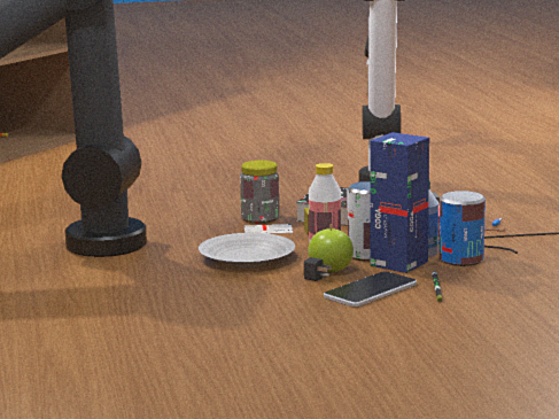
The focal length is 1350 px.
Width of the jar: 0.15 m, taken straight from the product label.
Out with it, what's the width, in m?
You said it's 0.15 m.
